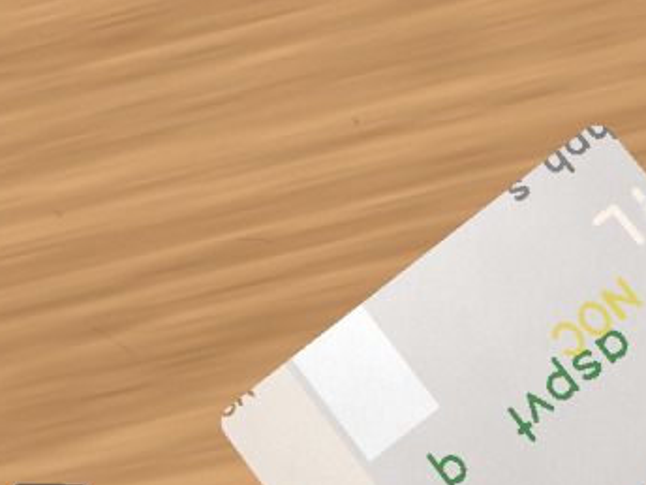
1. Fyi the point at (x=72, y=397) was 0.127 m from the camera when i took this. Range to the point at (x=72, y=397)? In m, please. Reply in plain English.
0.127 m.
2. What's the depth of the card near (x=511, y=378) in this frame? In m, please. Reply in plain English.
0.121 m.
